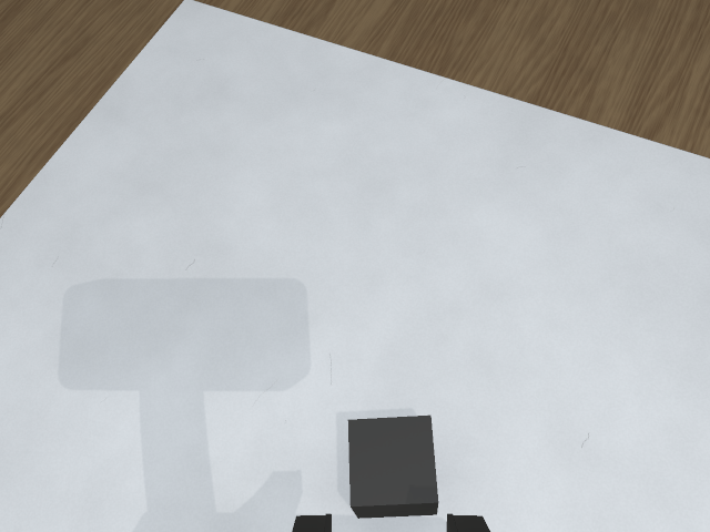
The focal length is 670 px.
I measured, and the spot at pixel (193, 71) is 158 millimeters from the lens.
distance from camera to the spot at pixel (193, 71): 158 millimeters
